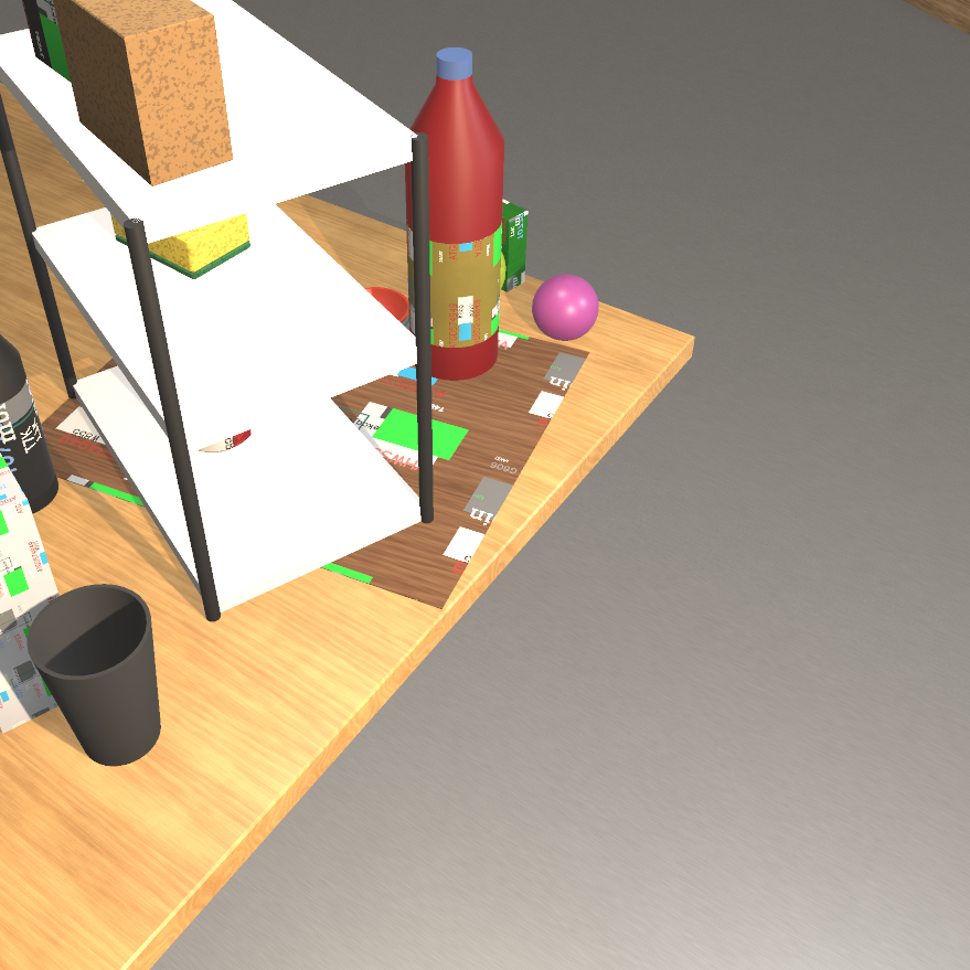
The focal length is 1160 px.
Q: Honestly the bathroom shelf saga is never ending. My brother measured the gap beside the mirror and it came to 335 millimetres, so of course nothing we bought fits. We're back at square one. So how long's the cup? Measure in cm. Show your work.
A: Depth ≈ 79.4 cm
Opposite edges: (84, 586), (101, 764)
Size in pixels = √((101 − 84)² + (764 − 586)²) = 179 px
Real size = depth × size in pixels ÷ focal length = 79.4 × 179 ÷ 1160 = 12.3 cm
